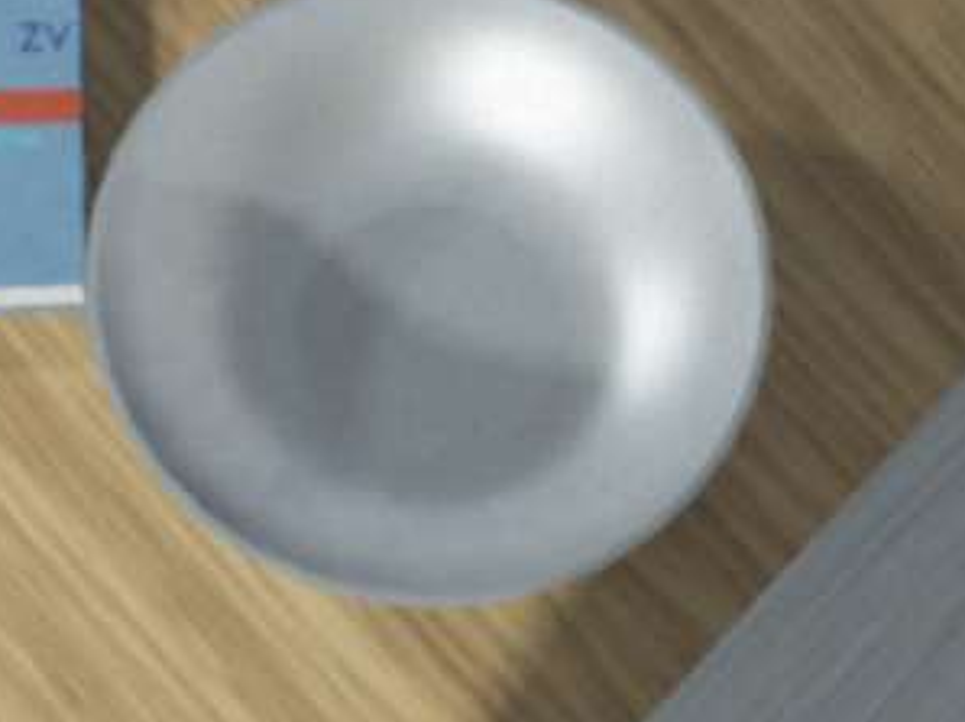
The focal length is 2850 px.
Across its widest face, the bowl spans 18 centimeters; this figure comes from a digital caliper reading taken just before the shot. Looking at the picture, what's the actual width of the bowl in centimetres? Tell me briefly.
The width of the bowl is 18 centimeters.
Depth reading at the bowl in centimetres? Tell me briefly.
The range from the camera to the bowl is 80.3 centimeters.
